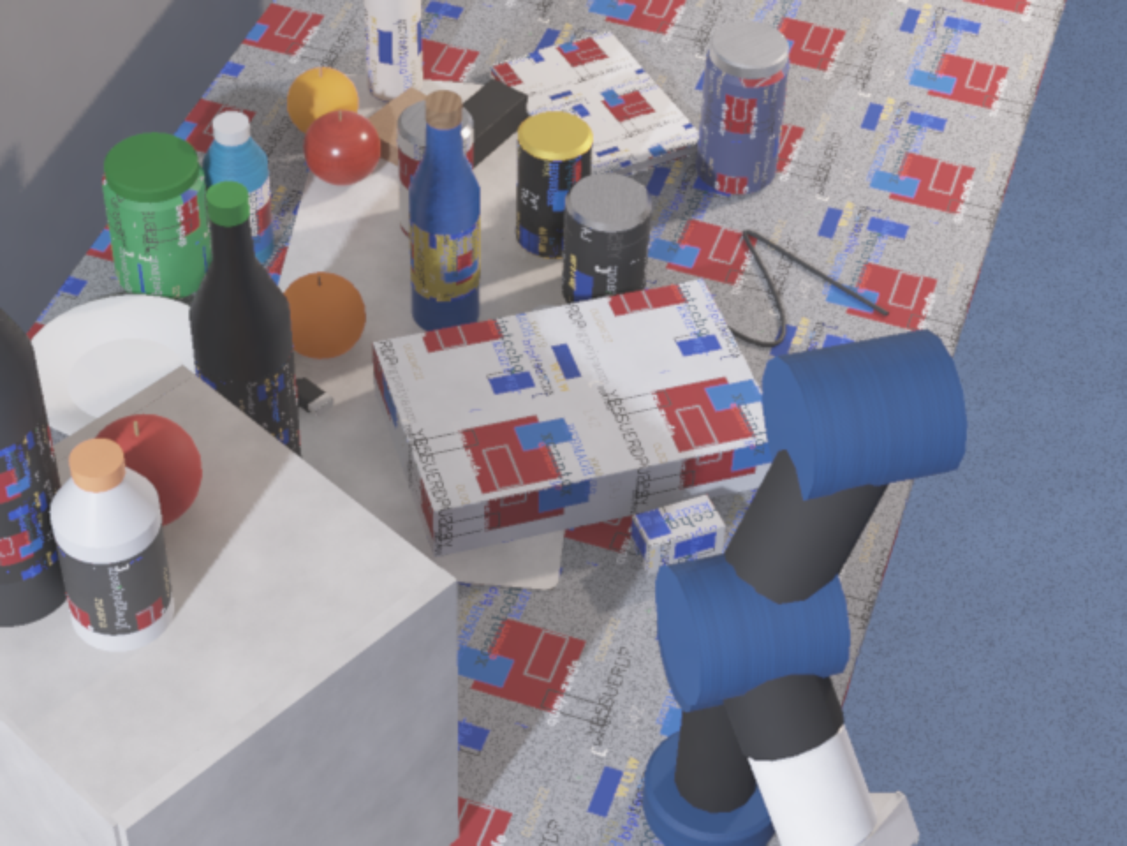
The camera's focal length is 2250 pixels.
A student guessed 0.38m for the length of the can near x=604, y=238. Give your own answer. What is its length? 0.11m
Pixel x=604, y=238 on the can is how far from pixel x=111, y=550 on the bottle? 0.72m
